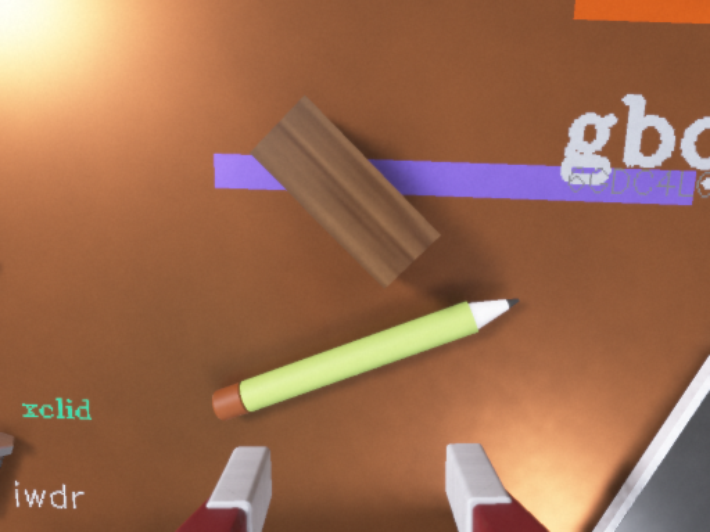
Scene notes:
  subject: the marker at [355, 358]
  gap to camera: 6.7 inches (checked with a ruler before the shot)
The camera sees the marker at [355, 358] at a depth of 6.7 inches.
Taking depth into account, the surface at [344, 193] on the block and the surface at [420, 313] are 2.3 inches apart.
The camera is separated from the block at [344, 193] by 5.6 inches.
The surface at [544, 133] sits 6.6 inches from the camera.
